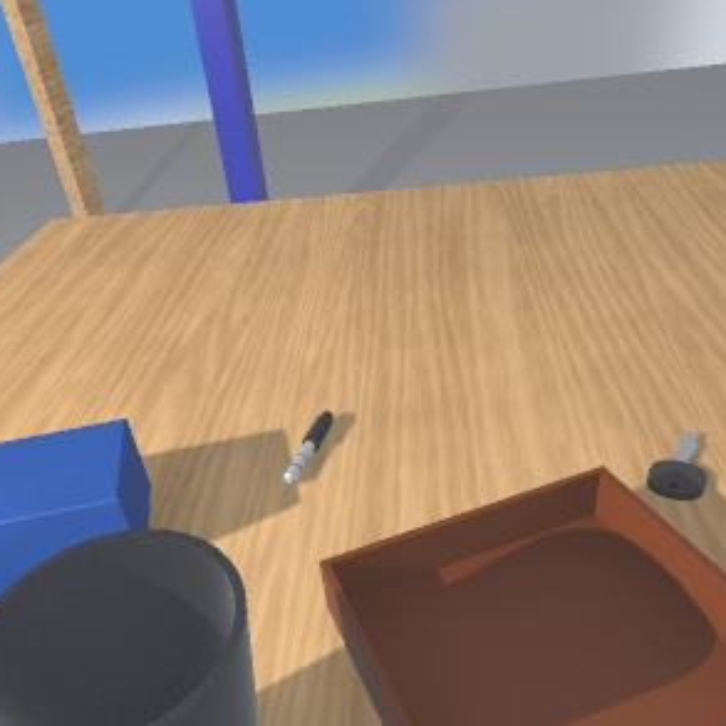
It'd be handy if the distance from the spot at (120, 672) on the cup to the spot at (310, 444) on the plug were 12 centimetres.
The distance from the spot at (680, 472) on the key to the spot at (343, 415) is 17 centimetres.
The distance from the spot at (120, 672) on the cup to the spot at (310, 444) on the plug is 17 centimetres.
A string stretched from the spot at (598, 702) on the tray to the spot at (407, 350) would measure 26 centimetres.
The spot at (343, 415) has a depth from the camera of 39 centimetres.
